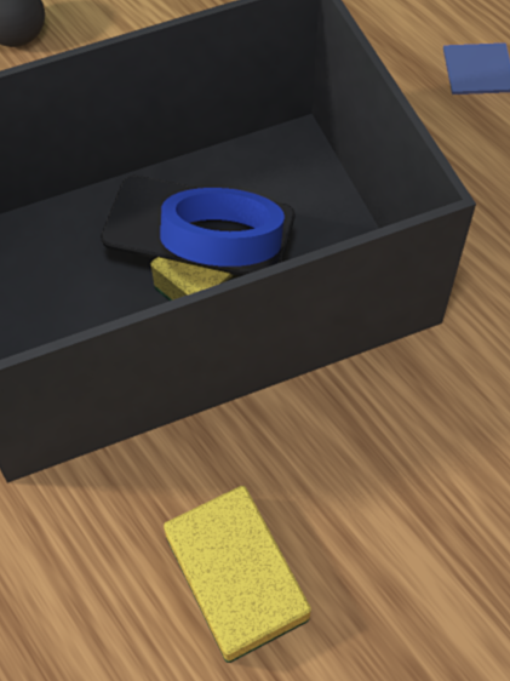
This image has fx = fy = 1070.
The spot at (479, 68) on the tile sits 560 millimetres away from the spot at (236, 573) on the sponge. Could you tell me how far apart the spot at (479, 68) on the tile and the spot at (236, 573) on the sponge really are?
560 millimetres.
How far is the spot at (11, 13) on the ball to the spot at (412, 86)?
Approximately 400 millimetres.
